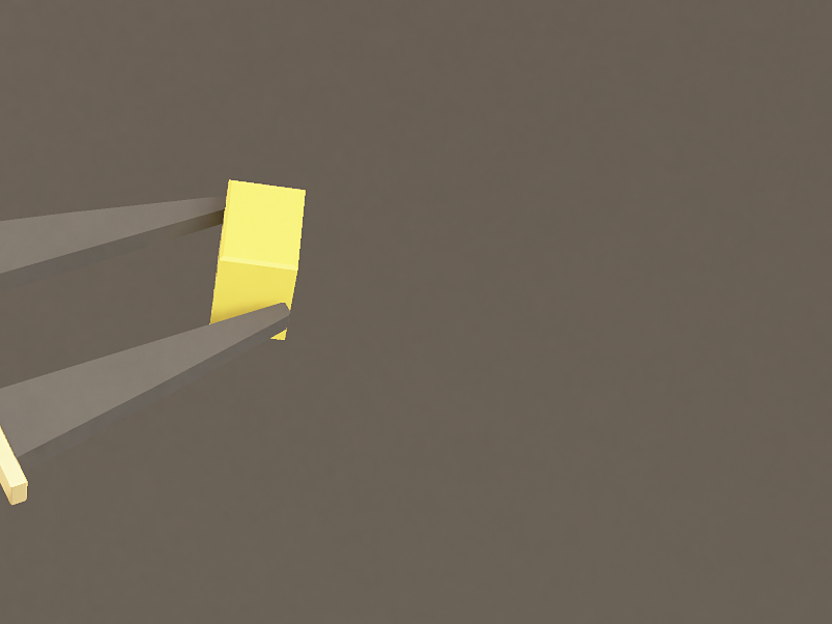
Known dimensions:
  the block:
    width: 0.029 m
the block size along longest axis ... 0.047 m
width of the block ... 0.029 m
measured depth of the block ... 0.864 m
